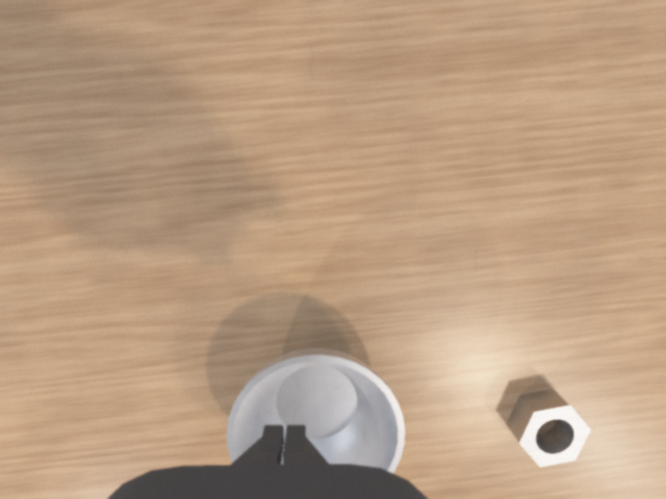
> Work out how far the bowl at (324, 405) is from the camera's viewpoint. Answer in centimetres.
23.2 centimetres.
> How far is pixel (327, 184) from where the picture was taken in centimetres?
21.3 centimetres.
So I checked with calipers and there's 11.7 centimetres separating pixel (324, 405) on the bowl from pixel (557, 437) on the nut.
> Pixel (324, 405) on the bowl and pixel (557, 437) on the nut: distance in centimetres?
11.7 centimetres.
